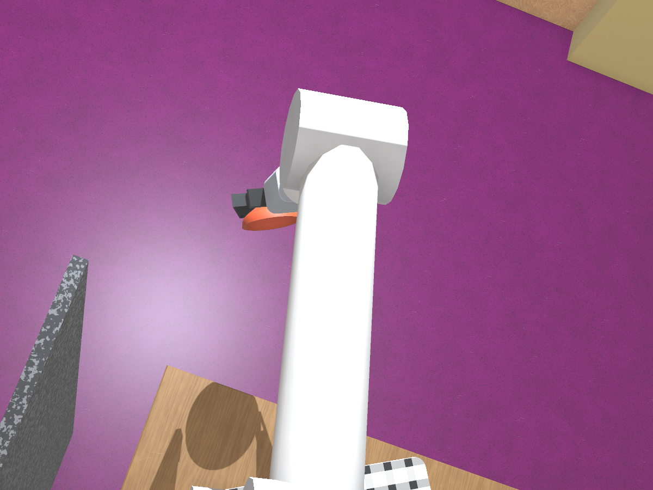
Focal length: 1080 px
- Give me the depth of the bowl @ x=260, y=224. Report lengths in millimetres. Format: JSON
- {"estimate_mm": 1491}
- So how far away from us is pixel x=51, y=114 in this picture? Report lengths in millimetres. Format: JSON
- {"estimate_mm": 2546}
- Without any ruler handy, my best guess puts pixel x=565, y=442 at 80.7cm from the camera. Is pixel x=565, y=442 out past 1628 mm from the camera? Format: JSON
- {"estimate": true}
